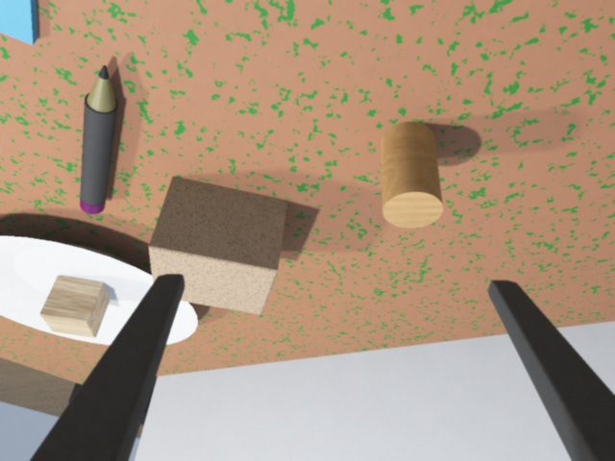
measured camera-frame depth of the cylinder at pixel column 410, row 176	20.2 cm
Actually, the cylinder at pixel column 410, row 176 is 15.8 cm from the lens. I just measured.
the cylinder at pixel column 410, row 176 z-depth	15.8 cm
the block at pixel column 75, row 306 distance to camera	29.4 cm
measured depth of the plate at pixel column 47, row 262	29.1 cm
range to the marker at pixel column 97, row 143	18.2 cm
